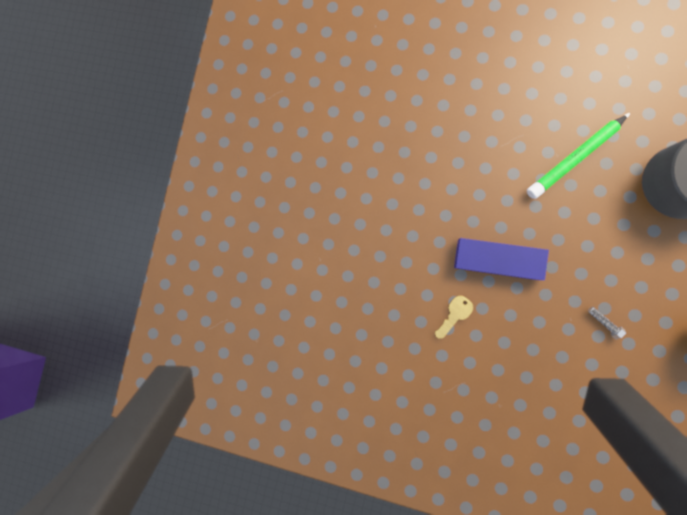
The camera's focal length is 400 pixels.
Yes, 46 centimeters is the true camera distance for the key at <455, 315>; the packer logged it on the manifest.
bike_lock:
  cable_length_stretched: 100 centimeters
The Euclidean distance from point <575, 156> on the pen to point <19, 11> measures 257 centimeters.
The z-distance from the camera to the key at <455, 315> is 46 centimeters.
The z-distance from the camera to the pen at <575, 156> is 44 centimeters.
